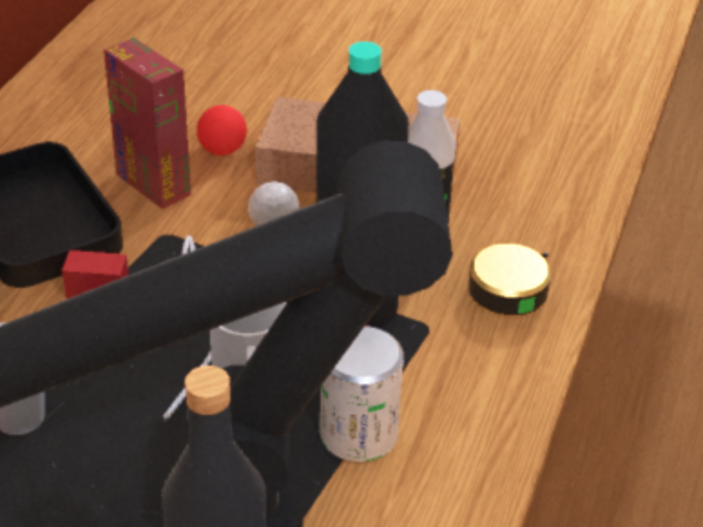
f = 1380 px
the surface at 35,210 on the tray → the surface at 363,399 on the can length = 53 centimeters
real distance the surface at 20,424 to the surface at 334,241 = 46 centimeters
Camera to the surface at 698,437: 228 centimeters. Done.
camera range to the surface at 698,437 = 228 centimeters
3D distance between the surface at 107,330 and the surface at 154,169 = 54 centimeters
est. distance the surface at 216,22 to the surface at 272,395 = 94 centimeters
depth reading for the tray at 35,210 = 156 centimeters
